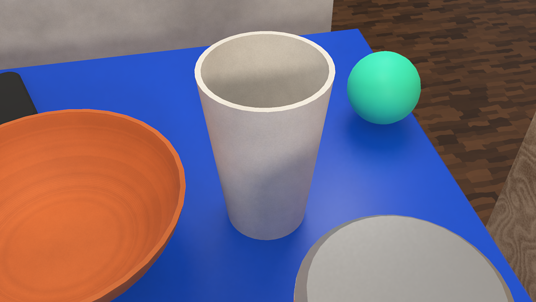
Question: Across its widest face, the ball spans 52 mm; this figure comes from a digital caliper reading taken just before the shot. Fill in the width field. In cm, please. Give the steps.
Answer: Actual size ≈ 5.2 cm (your figure)
There's nothing to calculate: the width is 5.2 cm.
